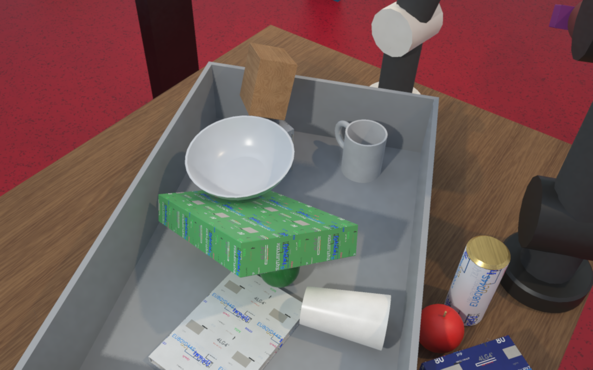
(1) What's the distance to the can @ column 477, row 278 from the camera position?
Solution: 26.8 inches
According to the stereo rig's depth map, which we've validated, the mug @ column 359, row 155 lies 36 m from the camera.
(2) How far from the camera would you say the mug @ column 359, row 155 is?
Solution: That 36 m doesn't fit this picture. I'd estimate 35.6 inches.
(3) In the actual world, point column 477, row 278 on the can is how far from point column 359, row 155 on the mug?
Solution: 11.8 inches
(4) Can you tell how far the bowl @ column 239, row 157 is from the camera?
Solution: 33.4 inches
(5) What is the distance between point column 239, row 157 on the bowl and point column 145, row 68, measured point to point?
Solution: 71.5 inches
